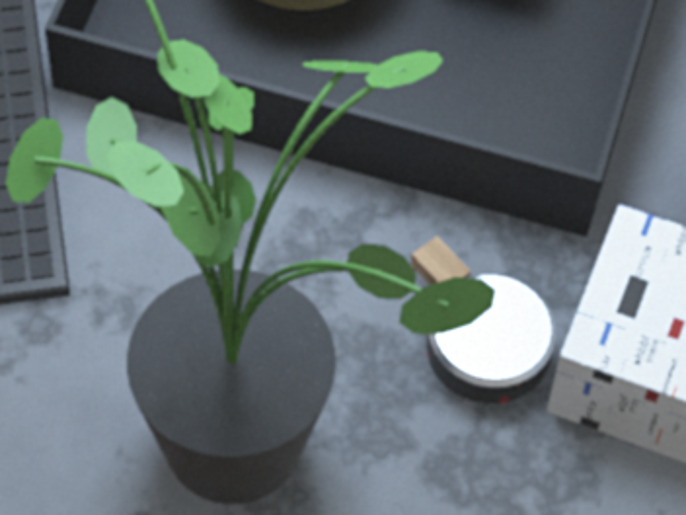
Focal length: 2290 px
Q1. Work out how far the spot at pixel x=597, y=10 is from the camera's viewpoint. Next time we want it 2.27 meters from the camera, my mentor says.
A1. 1.7 meters.

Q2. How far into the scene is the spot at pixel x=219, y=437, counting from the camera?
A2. 1.4 meters.

